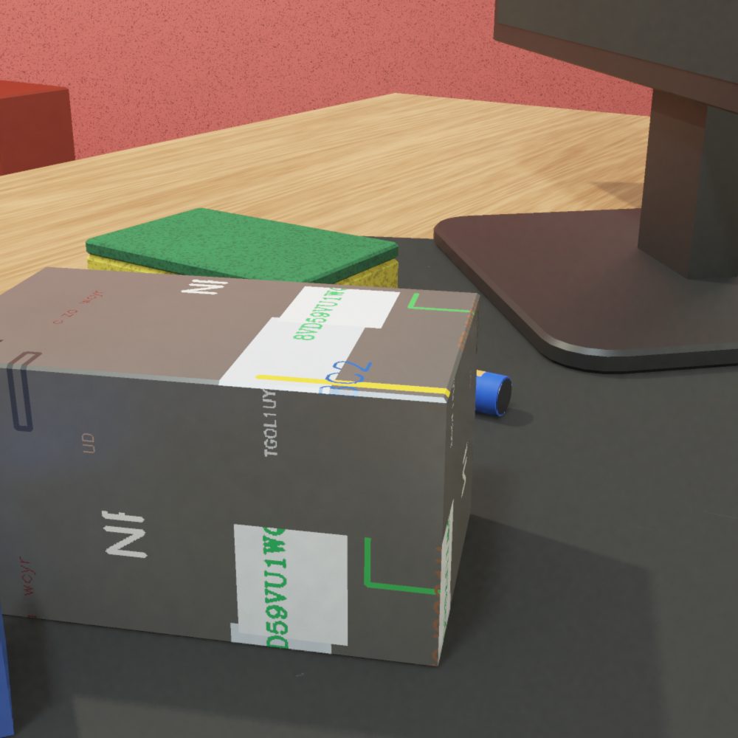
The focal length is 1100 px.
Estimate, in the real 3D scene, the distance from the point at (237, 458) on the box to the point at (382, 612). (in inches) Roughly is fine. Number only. 2
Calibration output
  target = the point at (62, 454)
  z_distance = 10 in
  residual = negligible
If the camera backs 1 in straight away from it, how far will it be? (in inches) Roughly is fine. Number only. 11
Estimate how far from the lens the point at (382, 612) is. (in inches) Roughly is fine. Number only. 10
